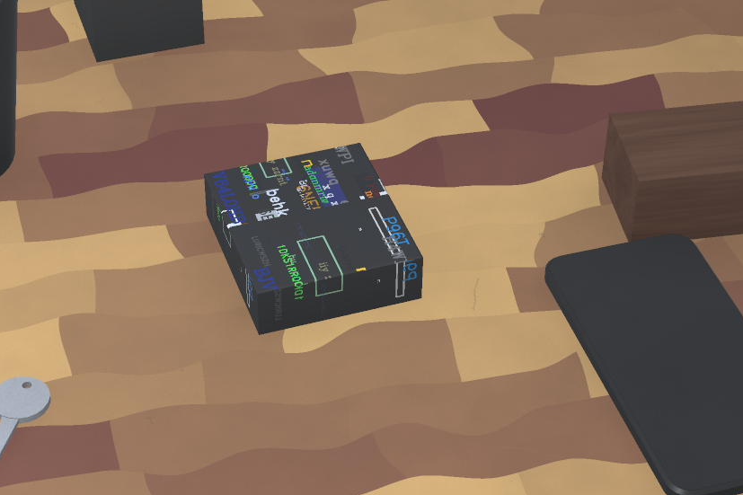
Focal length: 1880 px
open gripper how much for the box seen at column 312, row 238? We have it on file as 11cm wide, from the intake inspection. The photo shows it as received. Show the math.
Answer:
Physical span ≈ 11.0 cm (your figure)
Answer: 11.0 cm
